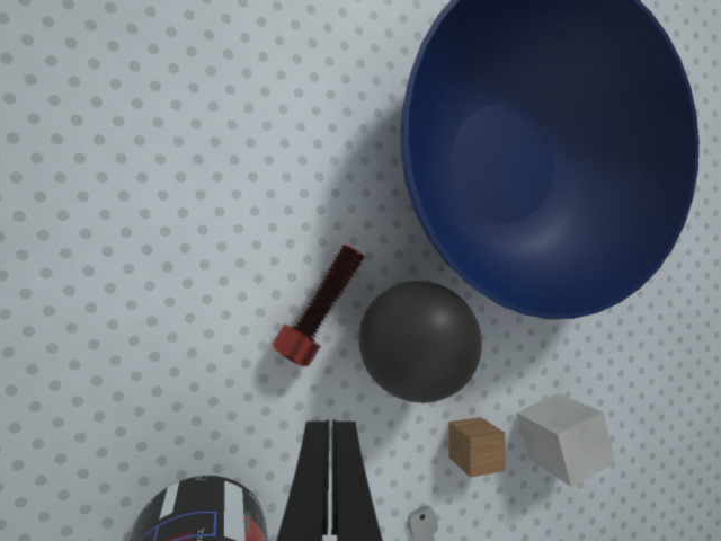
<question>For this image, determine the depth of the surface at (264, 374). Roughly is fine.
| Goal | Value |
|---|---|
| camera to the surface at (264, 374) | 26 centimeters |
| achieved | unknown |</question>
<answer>approximately 23 centimeters</answer>
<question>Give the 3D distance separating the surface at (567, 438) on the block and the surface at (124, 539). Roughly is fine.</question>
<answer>approximately 26 centimeters</answer>
